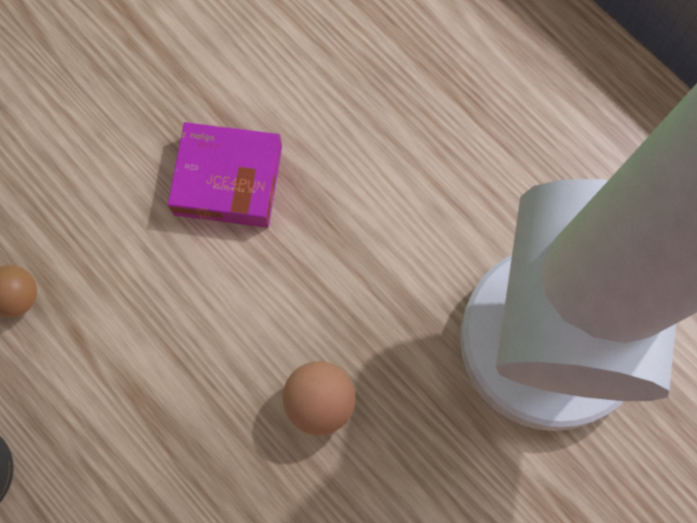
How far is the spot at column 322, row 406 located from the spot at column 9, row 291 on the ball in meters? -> 0.266 metres.
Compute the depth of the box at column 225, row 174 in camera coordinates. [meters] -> 0.854 metres.
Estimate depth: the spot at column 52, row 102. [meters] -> 0.906 metres.
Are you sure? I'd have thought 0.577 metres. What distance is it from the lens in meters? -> 0.906 metres.
